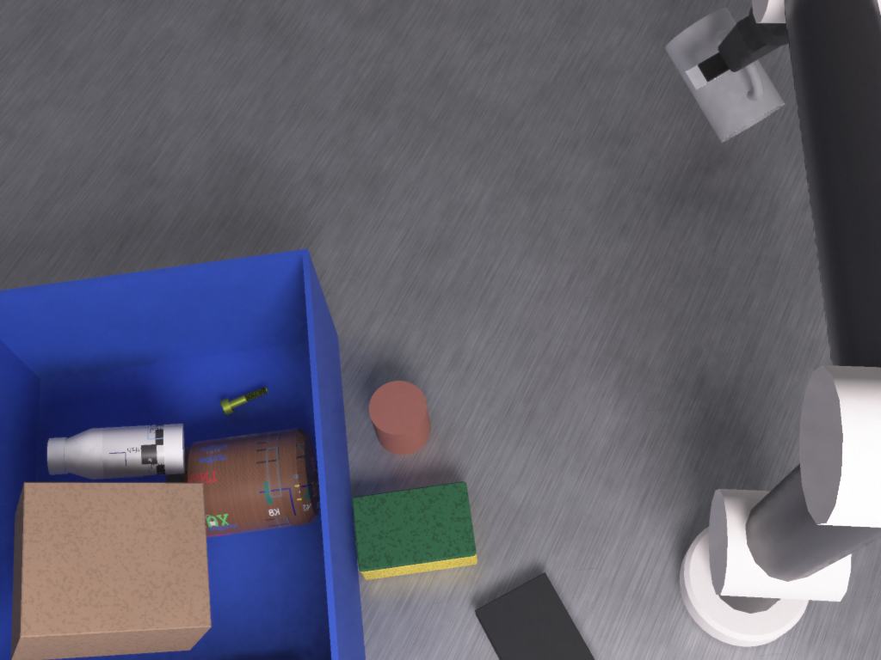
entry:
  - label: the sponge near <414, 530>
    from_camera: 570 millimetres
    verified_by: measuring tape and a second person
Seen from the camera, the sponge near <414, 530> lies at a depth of 570 millimetres.
